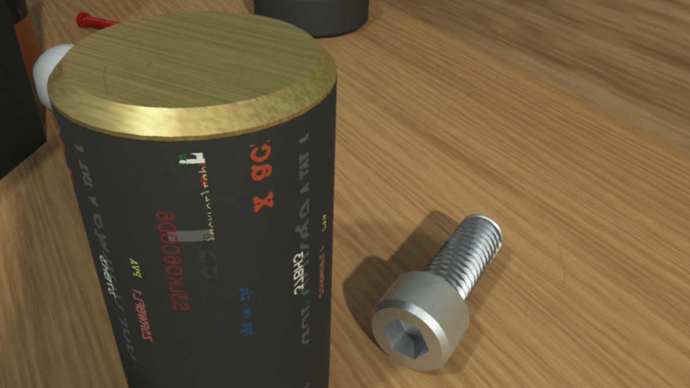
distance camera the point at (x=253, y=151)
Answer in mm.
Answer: 122 mm
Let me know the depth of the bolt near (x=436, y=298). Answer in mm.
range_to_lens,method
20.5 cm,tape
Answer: 205 mm
